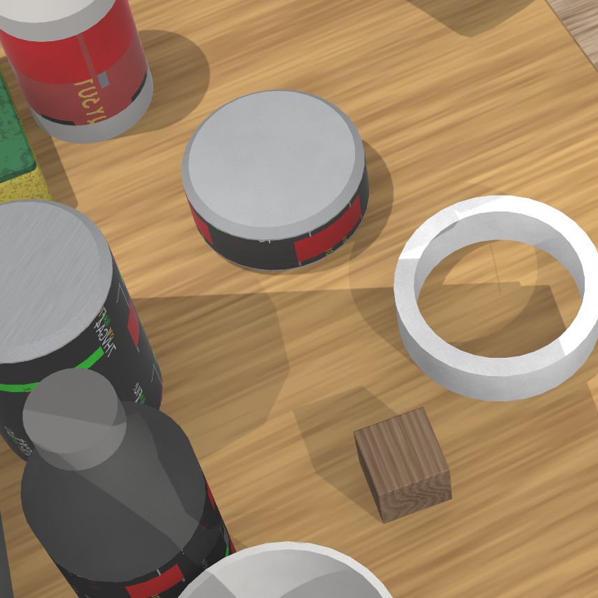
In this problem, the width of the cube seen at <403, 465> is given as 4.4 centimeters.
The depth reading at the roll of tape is 94.8 centimeters.
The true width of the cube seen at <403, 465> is 4.4 centimeters.
